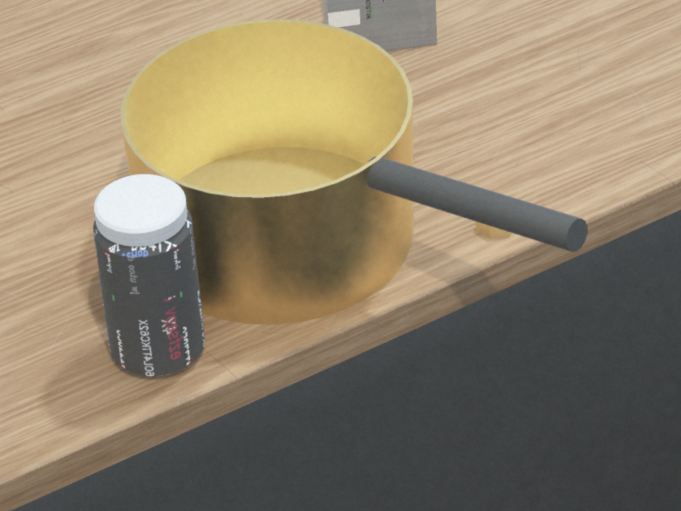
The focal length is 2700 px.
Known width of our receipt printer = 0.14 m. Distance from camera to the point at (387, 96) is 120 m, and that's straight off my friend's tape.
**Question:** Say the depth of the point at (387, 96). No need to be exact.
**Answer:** That 120 m doesn't fit this picture. I'd estimate 1.9 m.

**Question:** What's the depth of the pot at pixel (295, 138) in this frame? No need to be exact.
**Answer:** 2 m.

